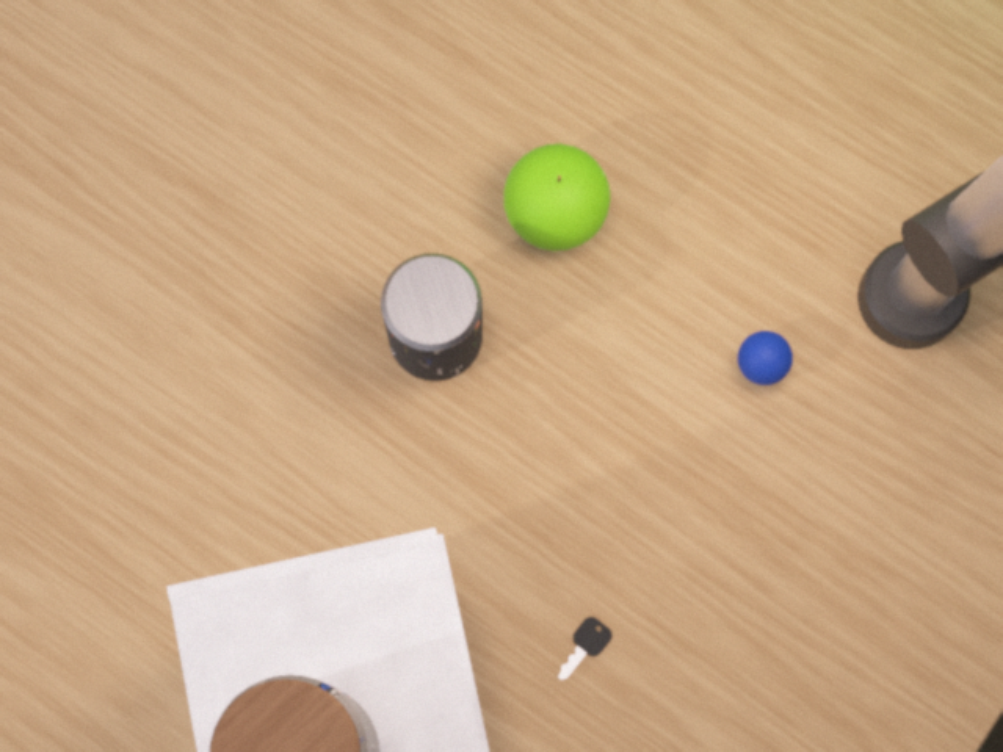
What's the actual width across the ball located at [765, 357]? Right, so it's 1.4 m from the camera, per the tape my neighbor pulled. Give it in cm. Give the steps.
Distance from the camera = 140.0 cm (given)
Edges: (737, 357), (792, 357)
Span in the image = 792 - 737 = 55 px
Focal length ≈ 1730 px
Actual span = distance from the camera · span in the image / focal length = 140.0 · 55 / 1730 = 4.5 cm
